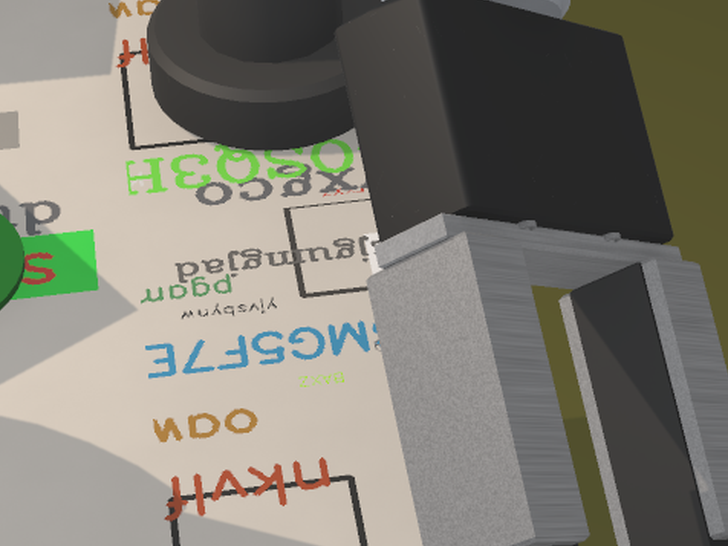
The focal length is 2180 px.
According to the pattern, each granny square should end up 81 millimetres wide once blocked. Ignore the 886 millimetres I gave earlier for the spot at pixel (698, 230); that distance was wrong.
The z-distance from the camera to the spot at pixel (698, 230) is 1904 millimetres.
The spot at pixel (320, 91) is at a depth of 981 millimetres.
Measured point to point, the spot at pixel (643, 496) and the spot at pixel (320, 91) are 470 millimetres apart.
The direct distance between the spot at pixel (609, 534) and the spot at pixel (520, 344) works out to 1179 millimetres.
